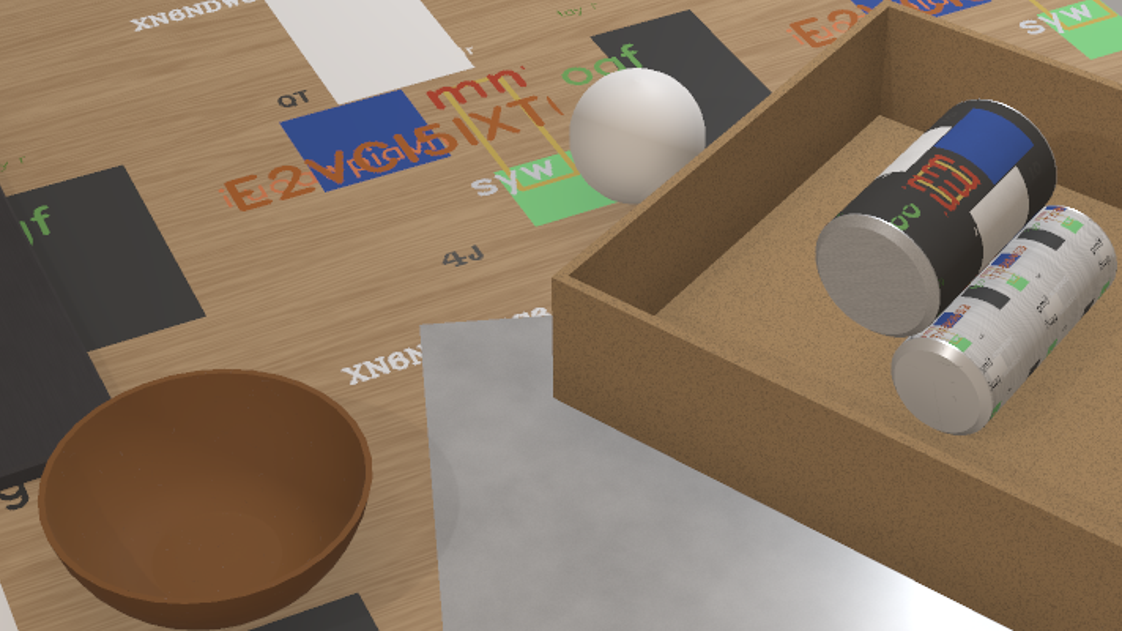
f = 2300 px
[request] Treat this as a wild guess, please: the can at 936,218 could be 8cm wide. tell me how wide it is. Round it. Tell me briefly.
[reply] About 6cm across.
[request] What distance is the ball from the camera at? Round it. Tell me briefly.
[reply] About 119cm.
